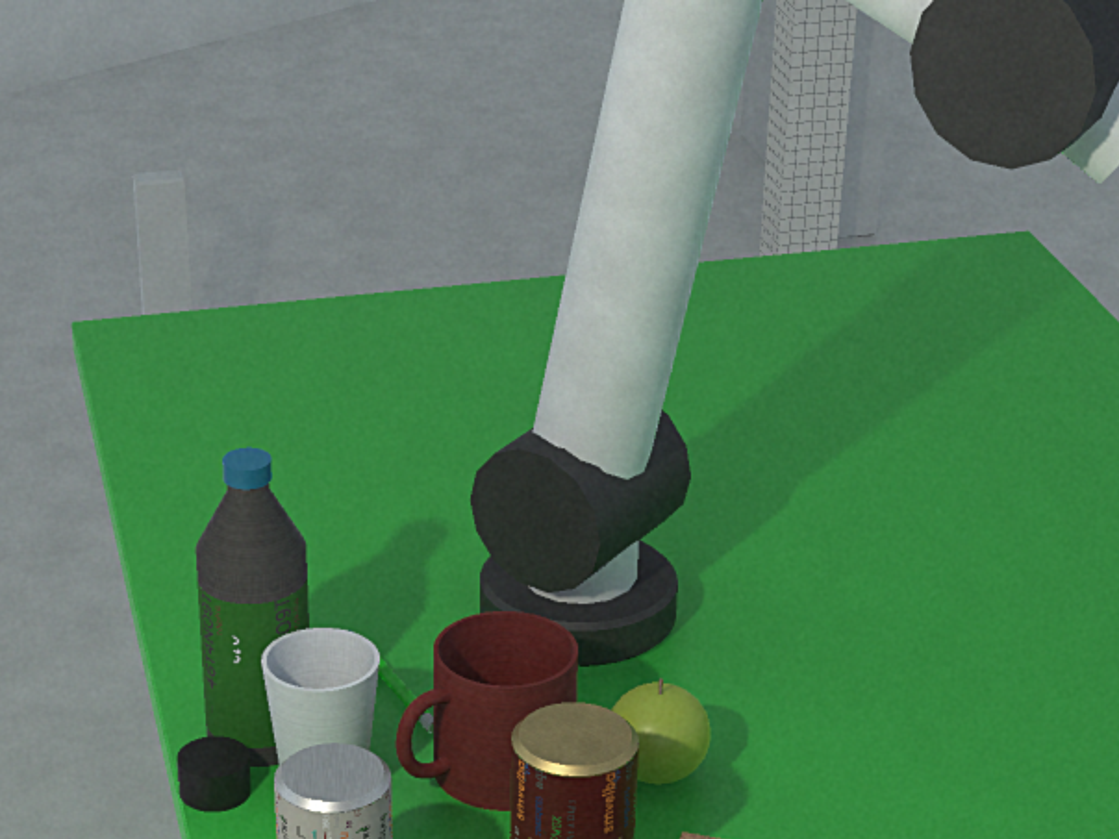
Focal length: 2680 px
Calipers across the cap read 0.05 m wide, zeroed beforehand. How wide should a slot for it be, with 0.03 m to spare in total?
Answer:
0.08 m
